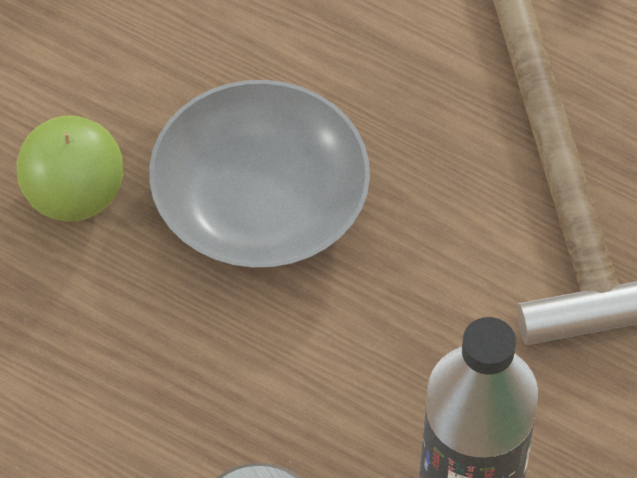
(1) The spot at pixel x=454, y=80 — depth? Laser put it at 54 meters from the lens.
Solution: About 2.09 meters, going by the photo. Is 54 meters a typo?
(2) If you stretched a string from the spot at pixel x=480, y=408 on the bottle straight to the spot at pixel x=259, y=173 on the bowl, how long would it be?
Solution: about 0.33 meters
